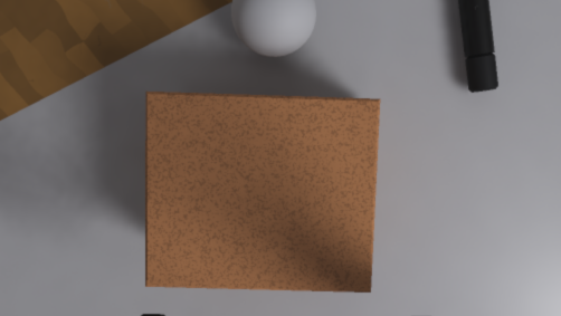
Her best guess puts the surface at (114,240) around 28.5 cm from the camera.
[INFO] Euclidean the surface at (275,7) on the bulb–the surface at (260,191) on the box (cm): 5.8
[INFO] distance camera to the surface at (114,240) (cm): 19.2
